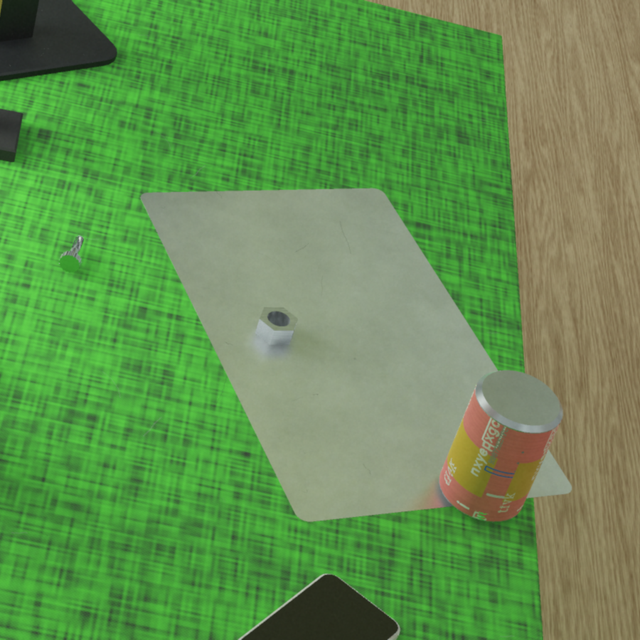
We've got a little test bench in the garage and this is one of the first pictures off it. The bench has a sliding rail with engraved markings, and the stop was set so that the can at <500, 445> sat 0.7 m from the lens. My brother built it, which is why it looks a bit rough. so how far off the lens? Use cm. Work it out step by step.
Distance = 70.0 cm, as given
So the depth is 70.0 cm.
